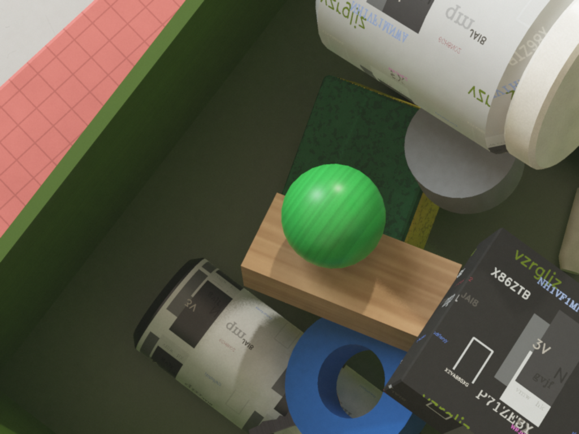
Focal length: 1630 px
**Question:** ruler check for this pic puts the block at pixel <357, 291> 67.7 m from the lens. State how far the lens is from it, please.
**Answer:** That 67.7 m doesn't fit this picture. I'd estimate 67.7 cm.

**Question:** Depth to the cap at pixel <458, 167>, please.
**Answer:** about 69.2 cm

